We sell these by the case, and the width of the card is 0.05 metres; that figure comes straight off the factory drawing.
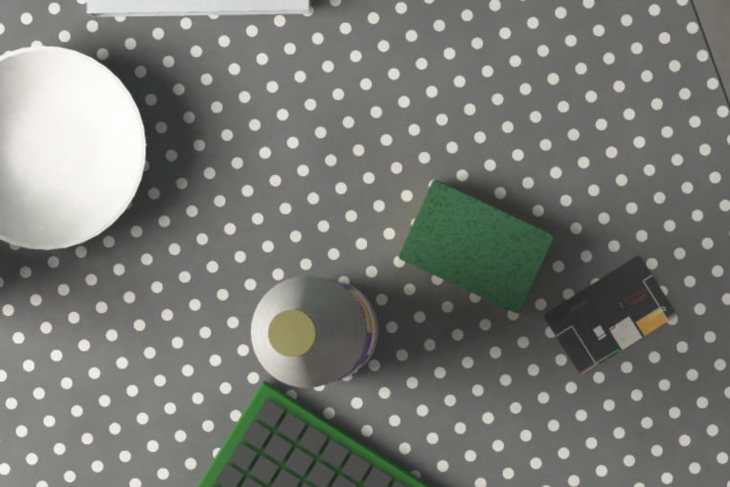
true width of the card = 0.05 metres
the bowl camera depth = 1.78 metres
